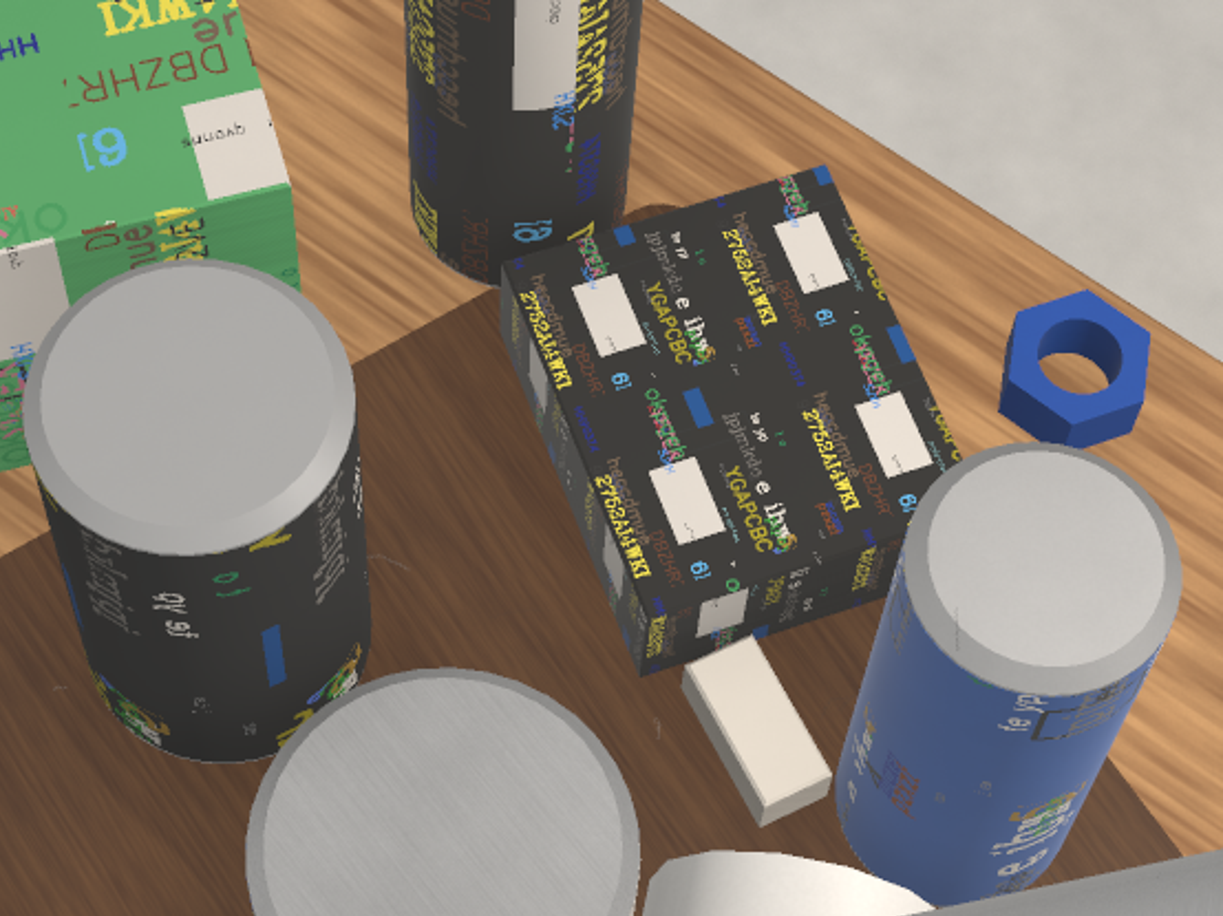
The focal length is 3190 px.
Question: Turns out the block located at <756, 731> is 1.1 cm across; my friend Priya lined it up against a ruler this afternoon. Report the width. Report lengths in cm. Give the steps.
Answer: Physical size = 1.1 cm (given)
There's nothing to calculate: the width is 1.1 cm.
